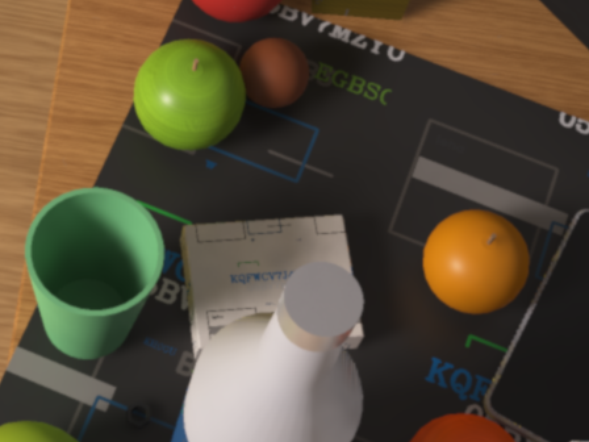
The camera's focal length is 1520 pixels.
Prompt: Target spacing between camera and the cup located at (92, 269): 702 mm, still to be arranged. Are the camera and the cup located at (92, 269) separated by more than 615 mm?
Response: yes

